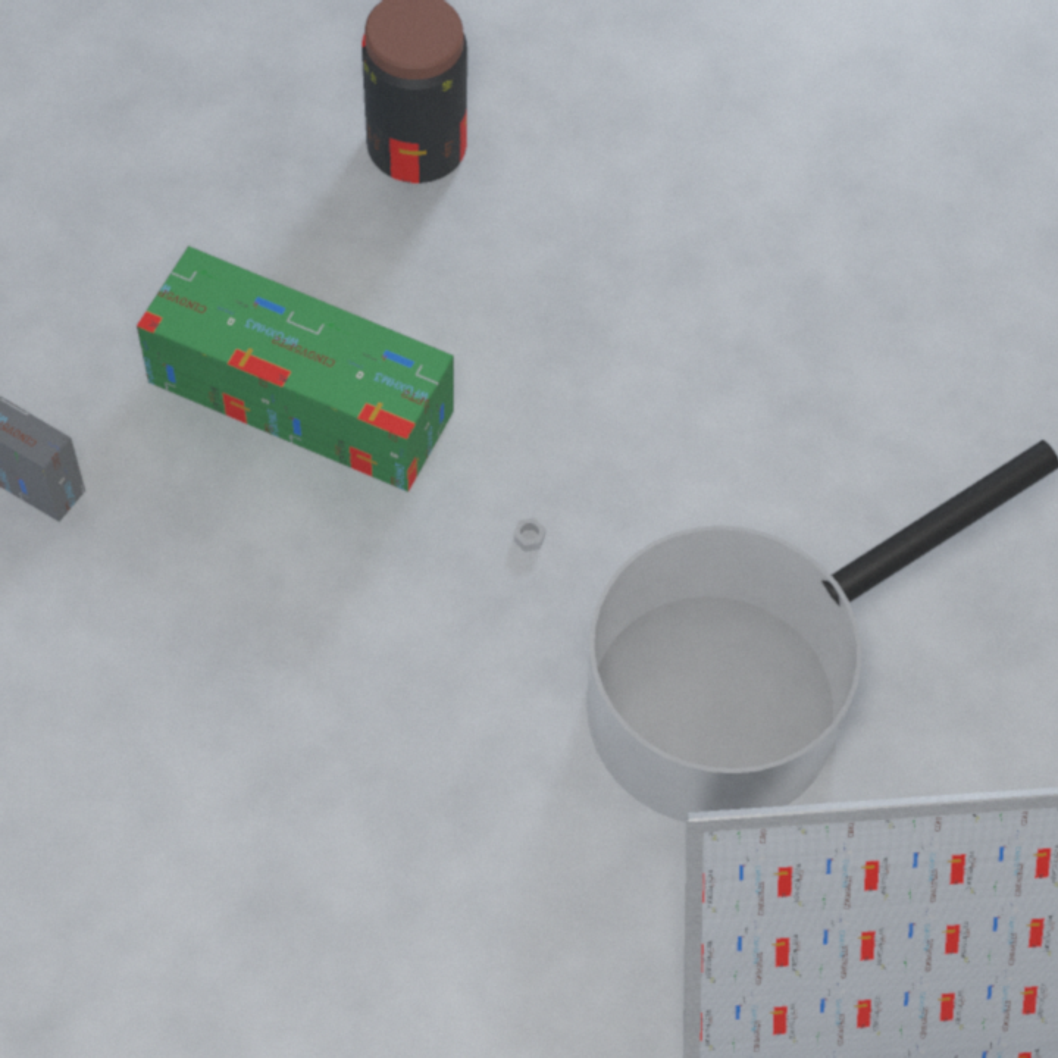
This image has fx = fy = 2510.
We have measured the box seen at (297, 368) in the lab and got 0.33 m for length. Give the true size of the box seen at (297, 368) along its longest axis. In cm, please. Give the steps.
Real size ≈ 33.0 cm, as given
So the length is 33.0 cm.
